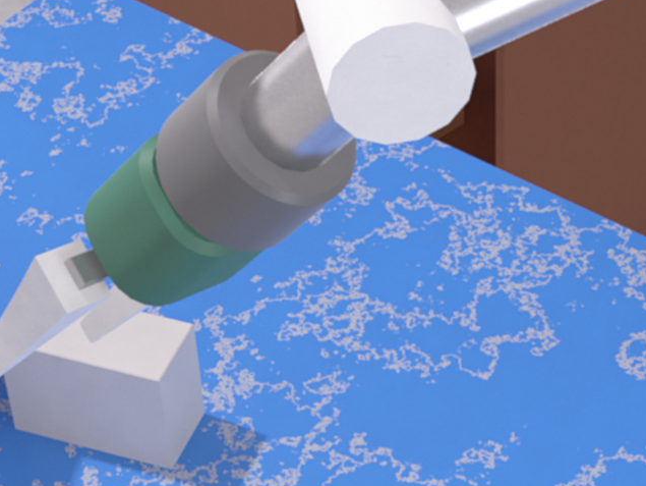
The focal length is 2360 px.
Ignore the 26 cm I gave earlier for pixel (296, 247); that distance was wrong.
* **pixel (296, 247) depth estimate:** 161 cm
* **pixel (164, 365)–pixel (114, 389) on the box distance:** 3.7 cm
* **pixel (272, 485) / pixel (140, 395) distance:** 10 cm
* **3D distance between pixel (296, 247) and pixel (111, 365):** 22.8 cm
